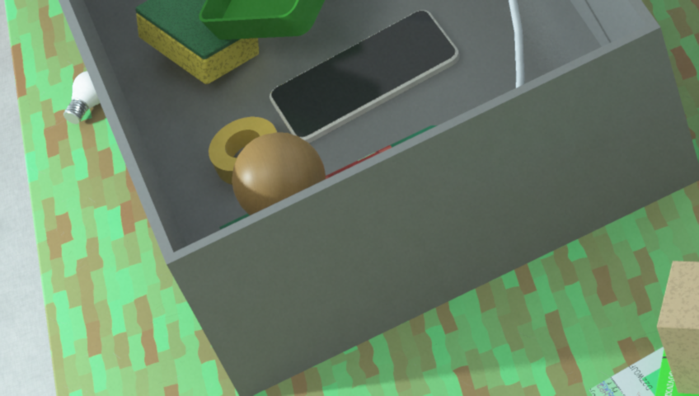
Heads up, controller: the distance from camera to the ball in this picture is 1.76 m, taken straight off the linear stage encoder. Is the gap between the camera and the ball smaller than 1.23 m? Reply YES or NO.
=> NO.
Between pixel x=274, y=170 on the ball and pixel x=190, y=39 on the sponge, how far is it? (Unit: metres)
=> 0.31
